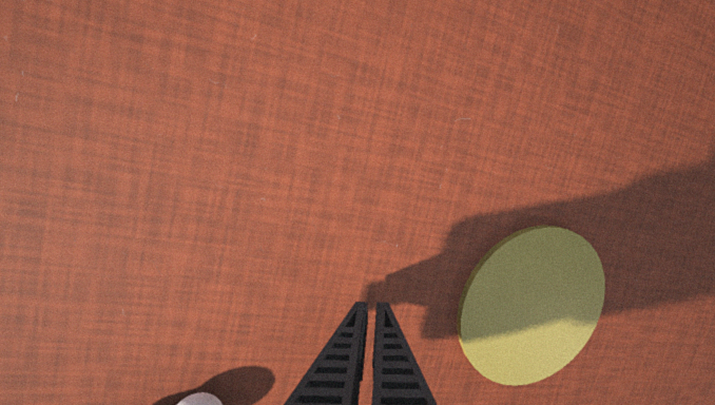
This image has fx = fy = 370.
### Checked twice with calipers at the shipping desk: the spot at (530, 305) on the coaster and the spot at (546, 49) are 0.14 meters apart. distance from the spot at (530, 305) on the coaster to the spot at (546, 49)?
0.14 meters.

